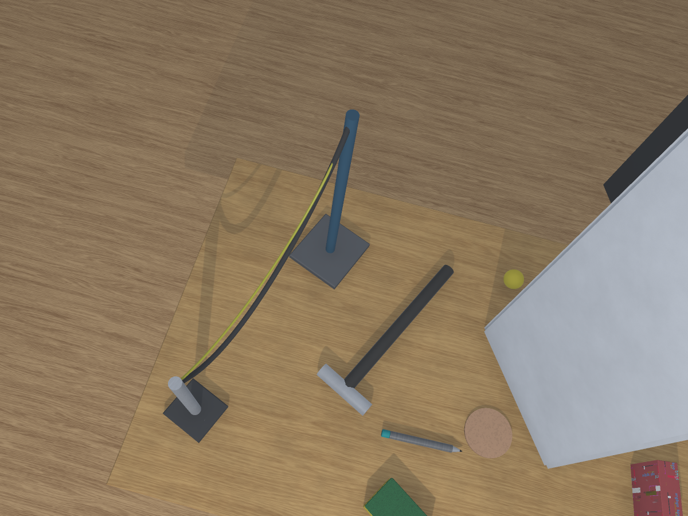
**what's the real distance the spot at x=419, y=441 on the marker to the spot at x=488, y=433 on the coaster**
13 centimetres

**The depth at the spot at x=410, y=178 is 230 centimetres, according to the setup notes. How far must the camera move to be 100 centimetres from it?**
130 centimetres

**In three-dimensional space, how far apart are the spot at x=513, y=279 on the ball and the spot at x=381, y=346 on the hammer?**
30.3 centimetres

